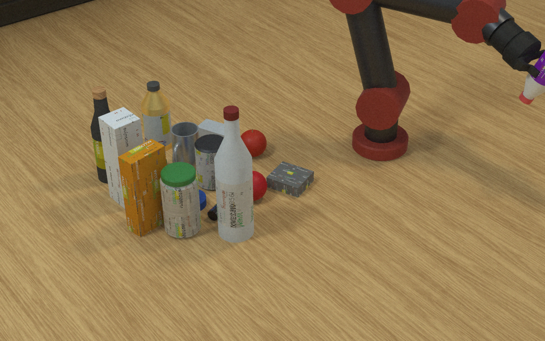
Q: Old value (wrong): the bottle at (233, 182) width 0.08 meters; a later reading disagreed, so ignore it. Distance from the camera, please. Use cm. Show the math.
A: Physical size ≈ 7.5 cm
Endpoints: (215, 175), (252, 172)
Size in the image = √((252 - 215)² + (175 - 172)²) = 37 px
Focal length ≈ 830 px
Depth = focal length × physical size / size in the image = 830 × 7.5 / 37 = 168.2 cm
